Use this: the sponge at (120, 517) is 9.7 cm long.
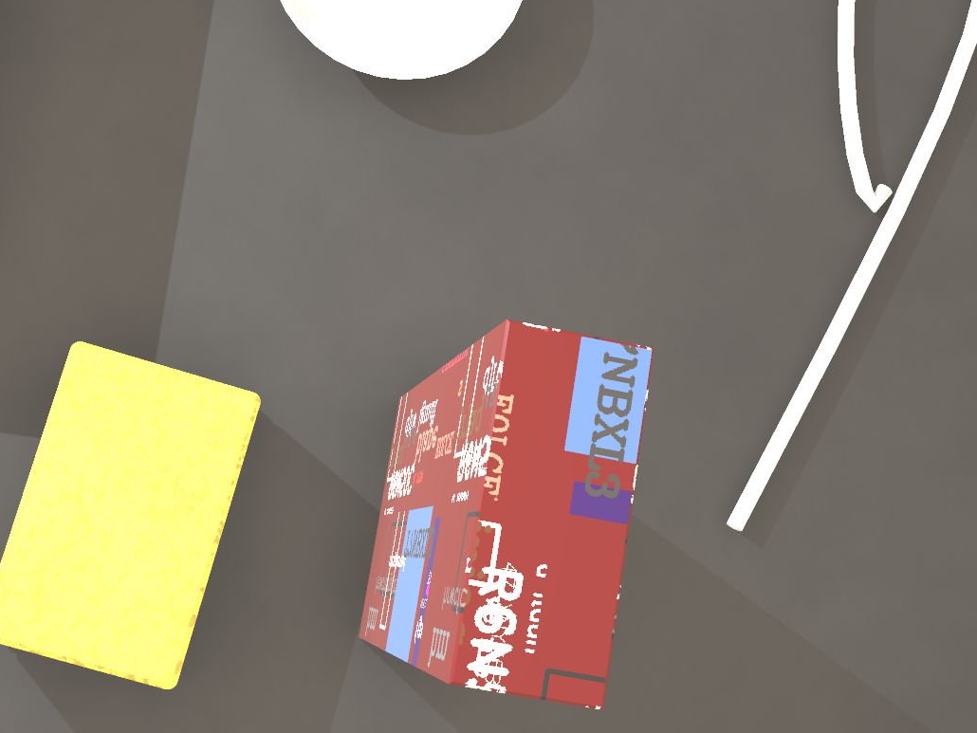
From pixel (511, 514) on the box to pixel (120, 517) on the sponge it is 16.5 cm.
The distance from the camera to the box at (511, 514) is 30.8 cm.
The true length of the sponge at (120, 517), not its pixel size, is 9.7 cm.
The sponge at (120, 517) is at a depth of 43 cm.
